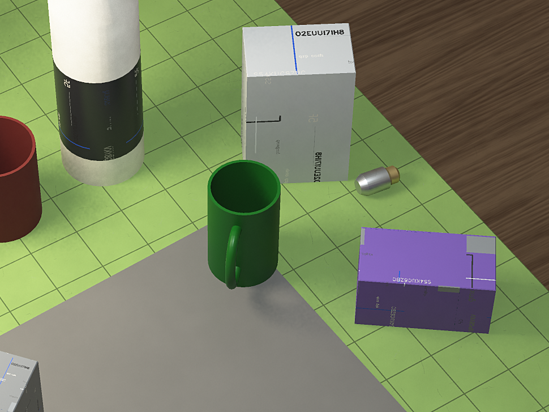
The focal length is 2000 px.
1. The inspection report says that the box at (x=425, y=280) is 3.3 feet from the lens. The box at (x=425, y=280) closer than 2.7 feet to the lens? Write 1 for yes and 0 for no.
0
